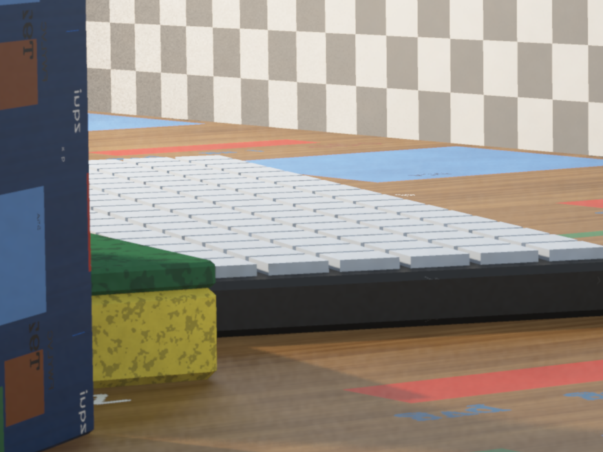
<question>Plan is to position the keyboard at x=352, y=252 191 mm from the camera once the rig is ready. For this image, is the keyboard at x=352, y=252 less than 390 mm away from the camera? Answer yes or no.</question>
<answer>No.</answer>
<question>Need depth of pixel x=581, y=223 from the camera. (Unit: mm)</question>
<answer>1123</answer>
